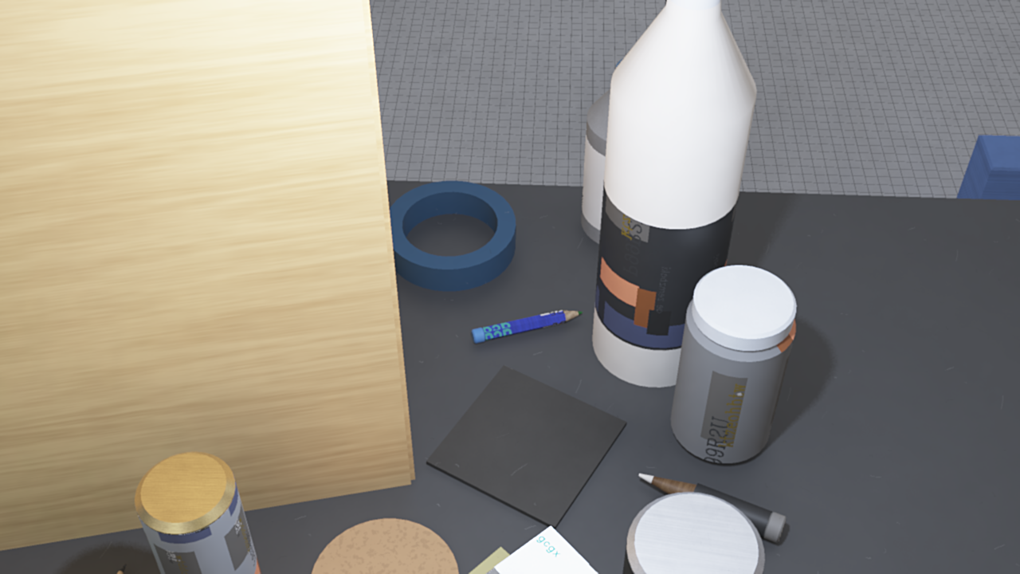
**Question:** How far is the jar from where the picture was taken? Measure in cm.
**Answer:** 73.3 cm.

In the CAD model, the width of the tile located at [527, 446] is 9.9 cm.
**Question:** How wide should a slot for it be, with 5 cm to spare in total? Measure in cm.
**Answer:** 14.9 cm.

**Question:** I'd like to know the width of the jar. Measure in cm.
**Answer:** 6.6 cm.

